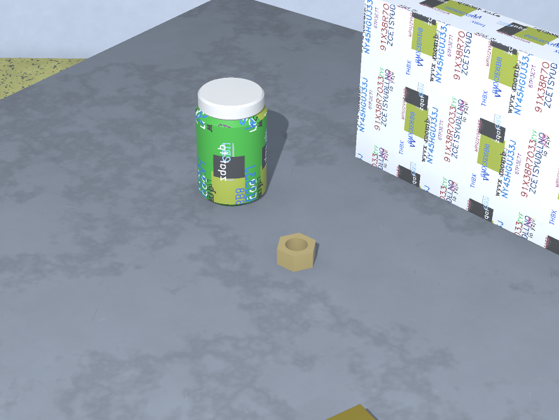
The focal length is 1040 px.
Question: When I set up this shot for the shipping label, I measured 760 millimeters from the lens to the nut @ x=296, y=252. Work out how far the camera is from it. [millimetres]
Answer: 760

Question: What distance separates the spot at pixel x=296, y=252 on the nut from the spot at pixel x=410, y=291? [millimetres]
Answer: 87

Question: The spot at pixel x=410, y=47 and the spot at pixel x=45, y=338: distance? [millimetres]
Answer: 352

